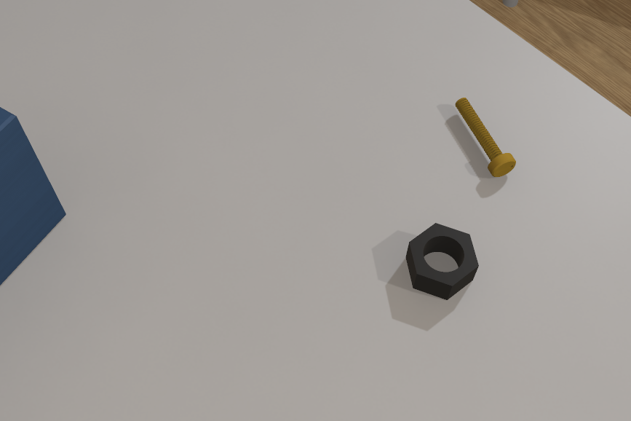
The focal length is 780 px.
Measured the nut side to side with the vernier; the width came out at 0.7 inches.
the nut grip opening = 0.7 inches
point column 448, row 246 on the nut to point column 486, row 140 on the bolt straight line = 1.4 inches
